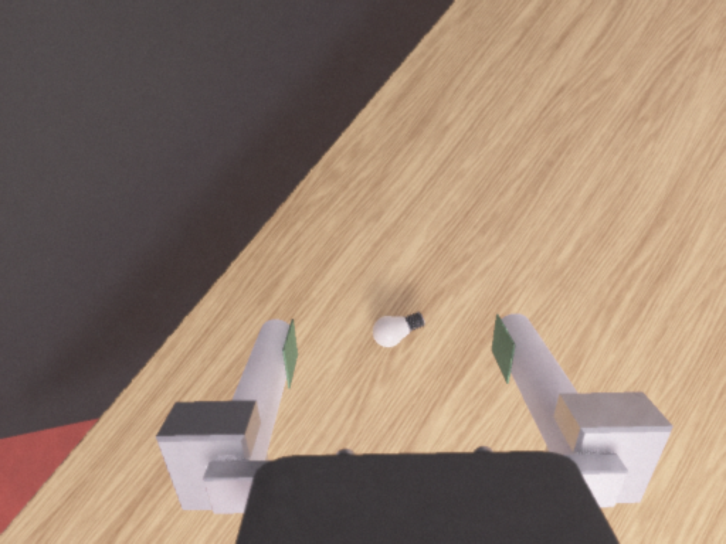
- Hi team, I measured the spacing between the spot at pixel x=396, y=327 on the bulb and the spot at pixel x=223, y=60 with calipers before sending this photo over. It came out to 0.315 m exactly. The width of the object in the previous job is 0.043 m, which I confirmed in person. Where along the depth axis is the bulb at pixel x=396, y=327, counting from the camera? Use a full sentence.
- Relative to the camera, the bulb at pixel x=396, y=327 sits at a depth of 0.36 m.
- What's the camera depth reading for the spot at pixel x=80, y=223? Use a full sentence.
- The spot at pixel x=80, y=223 has a depth from the camera of 0.373 m.
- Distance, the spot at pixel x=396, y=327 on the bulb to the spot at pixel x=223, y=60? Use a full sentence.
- The spot at pixel x=396, y=327 on the bulb and the spot at pixel x=223, y=60 are 0.315 m apart.
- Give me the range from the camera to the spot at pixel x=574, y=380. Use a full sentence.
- Along the camera's viewing axis, the spot at pixel x=574, y=380 is 0.374 m out.
